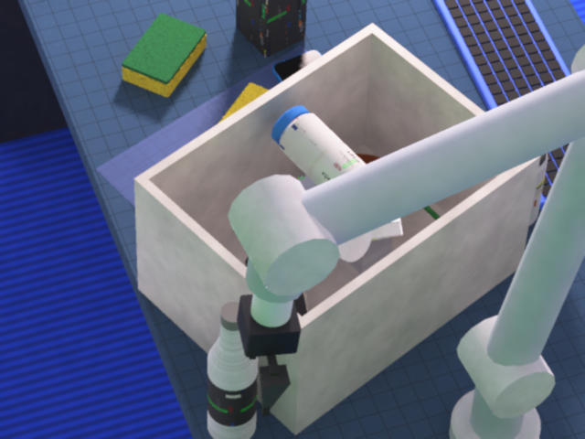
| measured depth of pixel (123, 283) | 3.87 metres |
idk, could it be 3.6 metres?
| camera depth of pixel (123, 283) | 3.87 metres |
